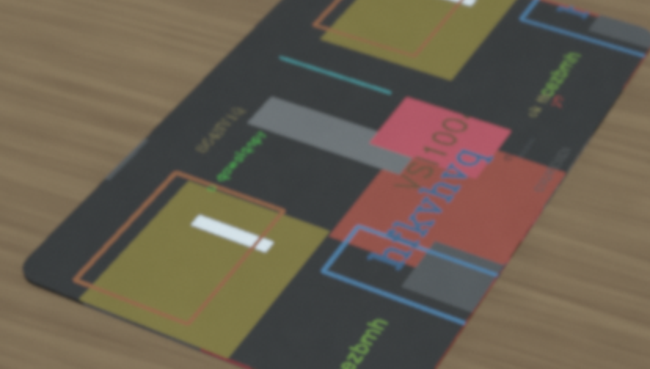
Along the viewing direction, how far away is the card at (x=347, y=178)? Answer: The card at (x=347, y=178) sits about 227 millimeters away.
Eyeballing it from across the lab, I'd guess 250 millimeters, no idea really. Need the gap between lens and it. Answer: Looks like 227 millimeters.
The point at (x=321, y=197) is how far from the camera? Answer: The depth is 224 millimeters.
